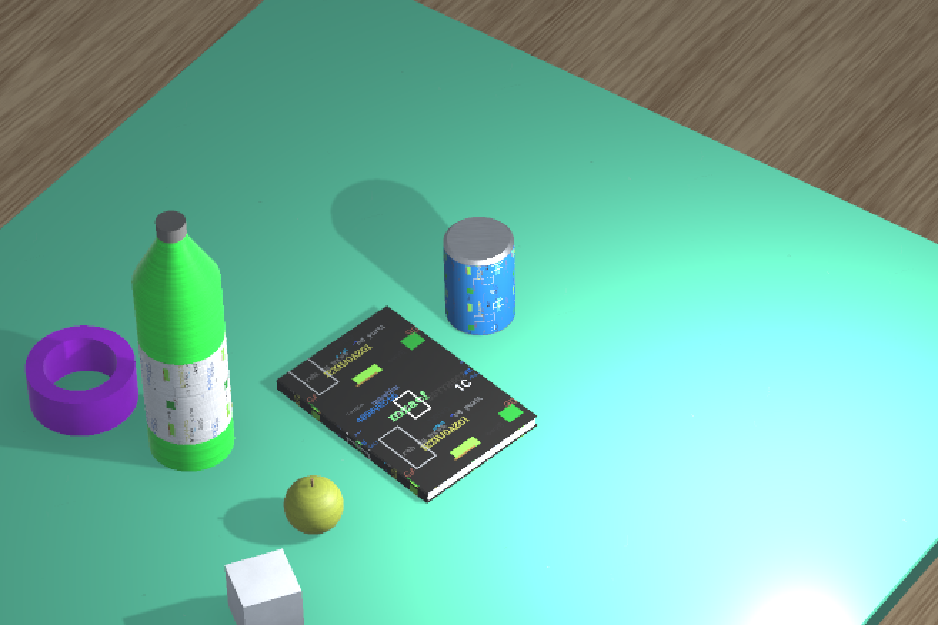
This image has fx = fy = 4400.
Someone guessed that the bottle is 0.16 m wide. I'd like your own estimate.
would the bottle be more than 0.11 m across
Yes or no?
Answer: No
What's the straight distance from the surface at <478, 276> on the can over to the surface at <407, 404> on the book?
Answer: About 0.15 m, straight-line.
